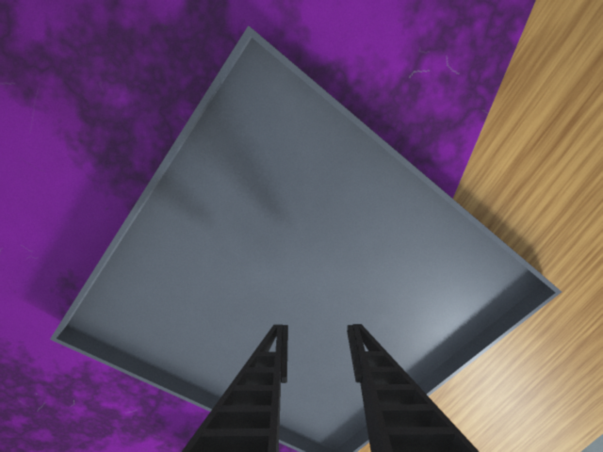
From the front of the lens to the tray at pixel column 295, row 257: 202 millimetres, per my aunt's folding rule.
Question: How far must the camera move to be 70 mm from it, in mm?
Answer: 132 mm.

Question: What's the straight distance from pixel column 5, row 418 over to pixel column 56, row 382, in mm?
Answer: 56 mm.

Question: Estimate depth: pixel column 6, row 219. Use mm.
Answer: 189 mm.

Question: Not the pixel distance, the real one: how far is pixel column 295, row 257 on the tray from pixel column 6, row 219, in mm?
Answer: 153 mm.

